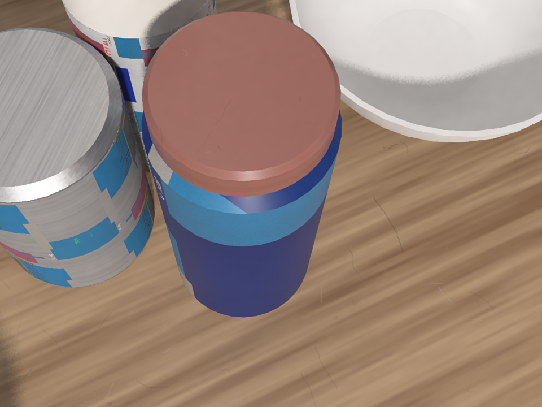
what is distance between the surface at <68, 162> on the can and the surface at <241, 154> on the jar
7.7 centimeters.
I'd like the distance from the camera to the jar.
19.9 centimeters.
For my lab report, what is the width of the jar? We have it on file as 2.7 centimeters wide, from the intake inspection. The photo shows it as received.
2.7 centimeters.
